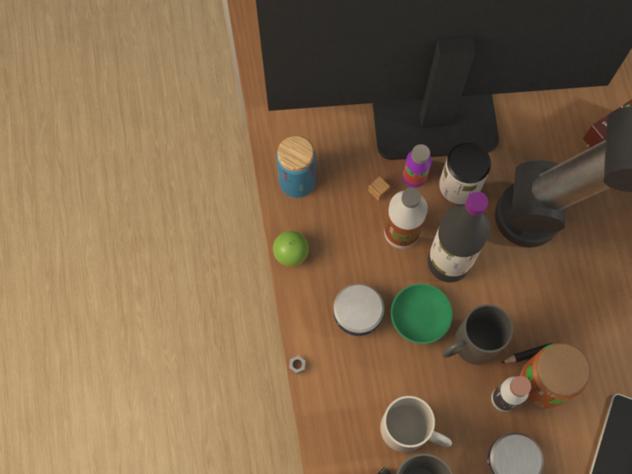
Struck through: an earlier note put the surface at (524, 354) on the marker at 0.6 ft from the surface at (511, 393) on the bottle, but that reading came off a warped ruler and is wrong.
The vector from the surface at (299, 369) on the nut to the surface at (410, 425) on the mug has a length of 0.7 ft.
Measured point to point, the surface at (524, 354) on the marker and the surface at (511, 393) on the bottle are 0.5 ft apart.
